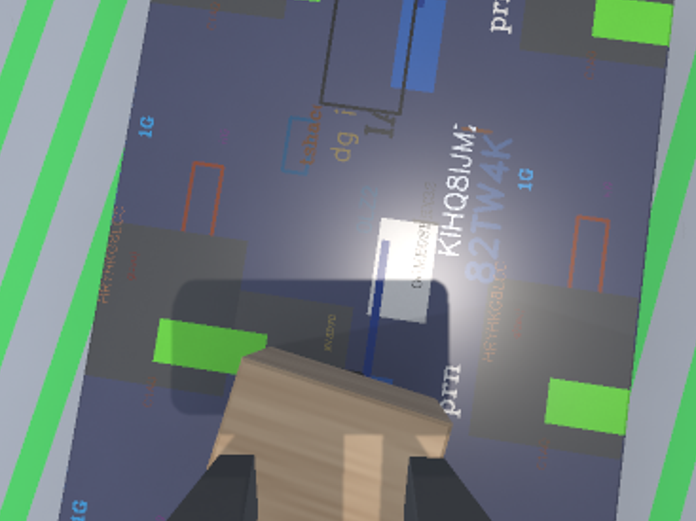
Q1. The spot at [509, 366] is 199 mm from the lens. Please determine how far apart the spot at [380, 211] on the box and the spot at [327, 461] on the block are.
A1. From the spot at [380, 211] on the box to the spot at [327, 461] on the block it is 72 mm.

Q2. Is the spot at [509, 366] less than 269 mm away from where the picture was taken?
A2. yep

